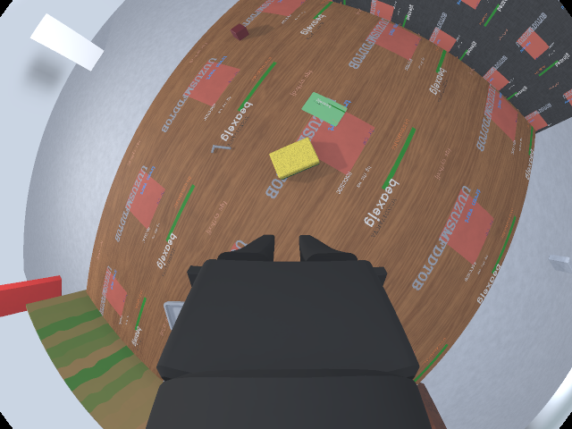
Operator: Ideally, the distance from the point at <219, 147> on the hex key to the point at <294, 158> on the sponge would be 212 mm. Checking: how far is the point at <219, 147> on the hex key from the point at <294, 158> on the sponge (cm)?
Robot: 18.1 cm.
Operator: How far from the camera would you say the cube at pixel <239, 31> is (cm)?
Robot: 43.6 cm.
